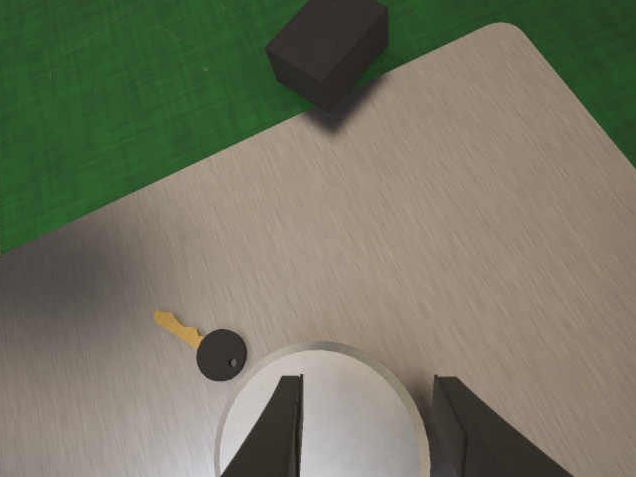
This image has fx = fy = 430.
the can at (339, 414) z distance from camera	165 mm
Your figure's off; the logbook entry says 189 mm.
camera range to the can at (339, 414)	189 mm
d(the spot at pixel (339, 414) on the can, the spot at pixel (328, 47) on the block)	209 mm
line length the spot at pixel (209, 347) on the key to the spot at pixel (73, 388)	89 mm
